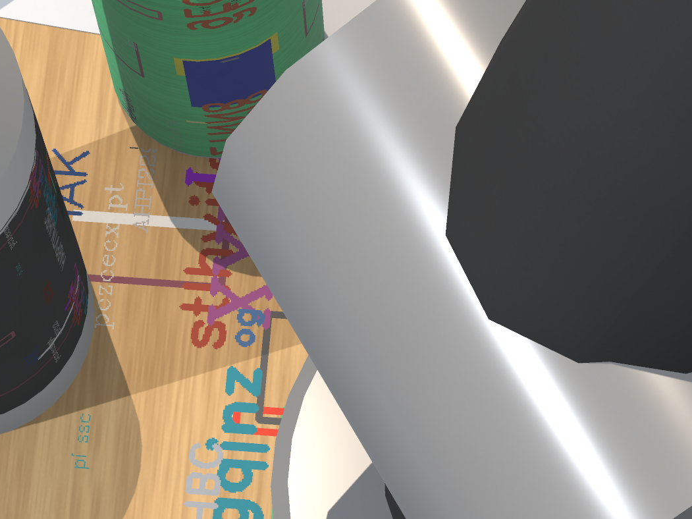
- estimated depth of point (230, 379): 72 centimetres
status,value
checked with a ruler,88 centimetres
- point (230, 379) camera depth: 88 centimetres
